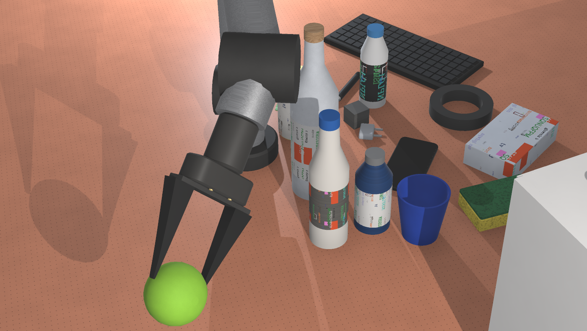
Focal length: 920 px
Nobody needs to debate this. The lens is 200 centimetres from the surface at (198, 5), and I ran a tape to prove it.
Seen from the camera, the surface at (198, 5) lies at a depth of 200 centimetres.
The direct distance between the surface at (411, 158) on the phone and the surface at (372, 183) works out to 21.3 centimetres.
